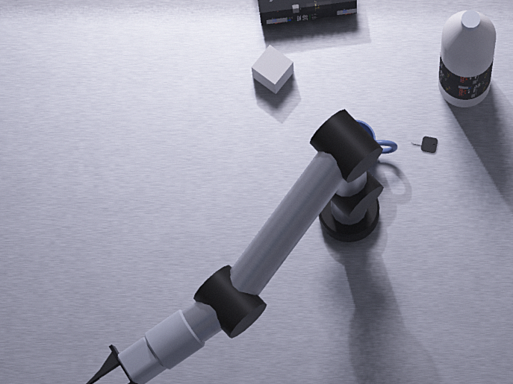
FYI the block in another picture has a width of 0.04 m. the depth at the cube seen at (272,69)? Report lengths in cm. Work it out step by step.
Actual span ≈ 6.1 cm
Edge pixels: (258, 58), (287, 80)
Apparent span = √((287 − 258)² + (80 − 58)²) = 36 px
Focal length ≈ 2910 px
Distance = focal length × actual span / apparent span = 2910 × 6.1 / 36 = 493.1 cm
